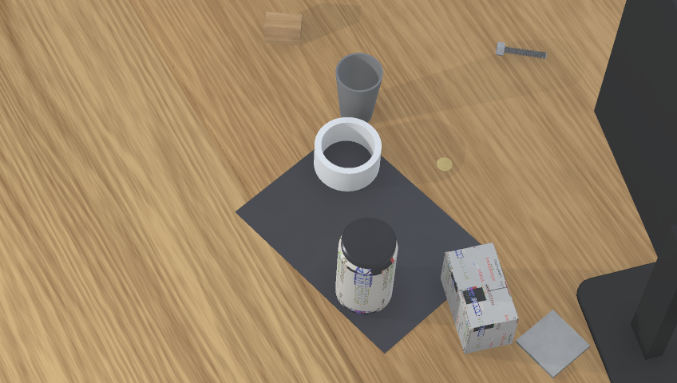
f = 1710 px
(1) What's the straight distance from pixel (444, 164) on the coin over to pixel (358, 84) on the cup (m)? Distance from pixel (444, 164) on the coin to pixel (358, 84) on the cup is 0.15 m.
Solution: 0.15 m
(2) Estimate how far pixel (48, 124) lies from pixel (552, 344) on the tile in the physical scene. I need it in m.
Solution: 1.18 m
